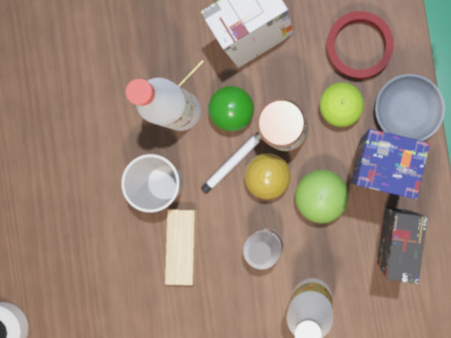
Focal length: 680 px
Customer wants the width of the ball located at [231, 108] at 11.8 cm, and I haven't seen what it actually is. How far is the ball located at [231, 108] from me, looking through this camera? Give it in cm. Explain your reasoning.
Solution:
Actual size ≈ 6.4 cm
Opposite edges: (208, 108), (253, 108)
Size in the image = 253 − 208 = 45 px
Distance from the camera = focal length × actual size ÷ size in the image = 680 × 6.4 ÷ 45 = 96.7 cm
